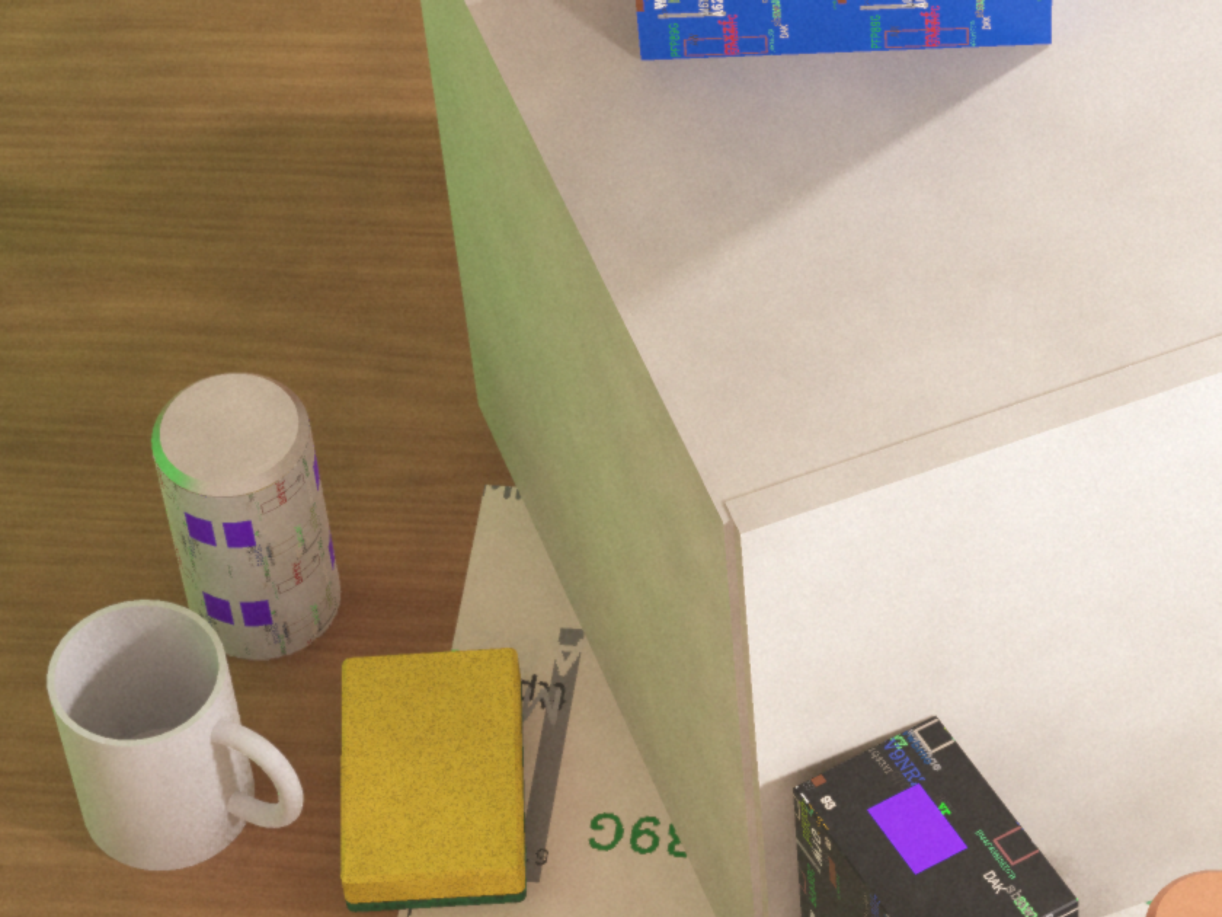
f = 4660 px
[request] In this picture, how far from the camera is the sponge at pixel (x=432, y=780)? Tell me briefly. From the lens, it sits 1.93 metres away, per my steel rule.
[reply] 1.93 metres.
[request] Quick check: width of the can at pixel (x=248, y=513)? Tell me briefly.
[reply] 0.06 metres wide.
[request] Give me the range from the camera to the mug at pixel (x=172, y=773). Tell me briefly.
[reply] That's 1.9 metres.
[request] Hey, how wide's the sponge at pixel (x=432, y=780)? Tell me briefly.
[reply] 0.08 metres wide.
